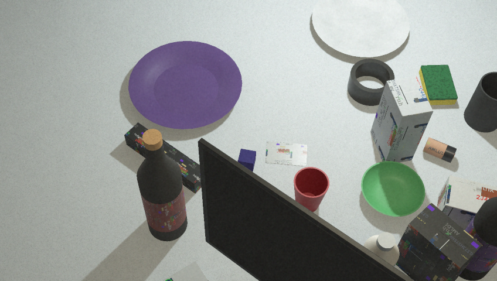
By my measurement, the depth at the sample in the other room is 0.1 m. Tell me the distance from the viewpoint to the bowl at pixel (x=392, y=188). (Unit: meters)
roughly 1.29 m
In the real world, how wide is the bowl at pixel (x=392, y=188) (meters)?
roughly 0.13 m
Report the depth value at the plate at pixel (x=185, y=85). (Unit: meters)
roughly 1.43 m
